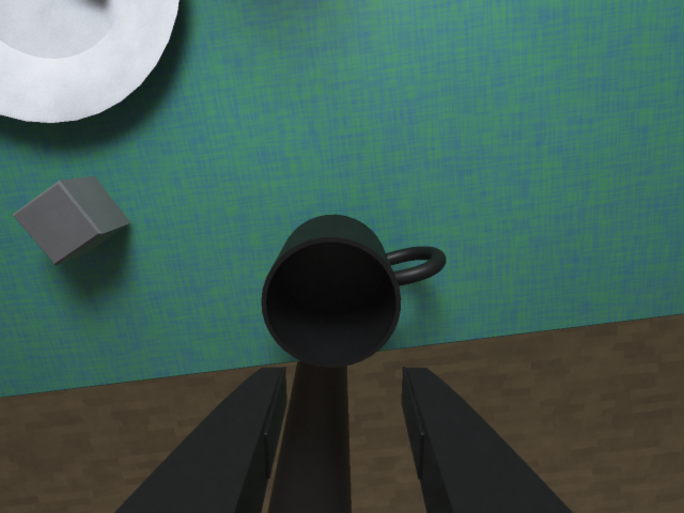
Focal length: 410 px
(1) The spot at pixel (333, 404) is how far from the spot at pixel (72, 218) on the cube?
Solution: roughly 40.7 cm
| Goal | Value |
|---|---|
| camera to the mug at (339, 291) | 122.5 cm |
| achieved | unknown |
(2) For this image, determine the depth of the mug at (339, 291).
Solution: roughly 32.5 cm
